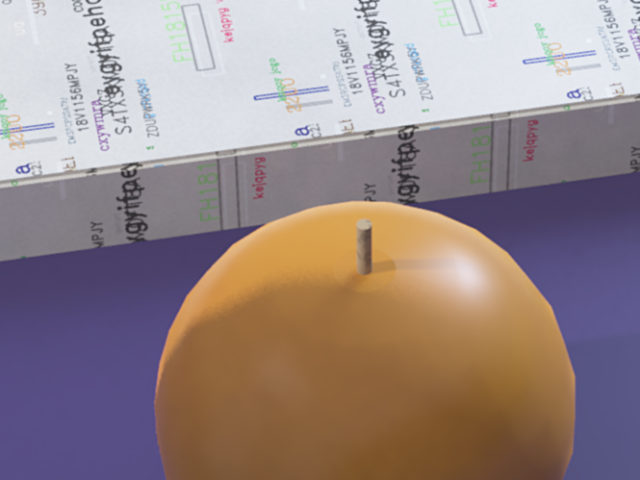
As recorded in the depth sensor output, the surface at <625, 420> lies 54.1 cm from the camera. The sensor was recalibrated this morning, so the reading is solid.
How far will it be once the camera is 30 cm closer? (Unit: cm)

24.1 cm

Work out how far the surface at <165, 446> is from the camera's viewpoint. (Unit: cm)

around 48.9 cm

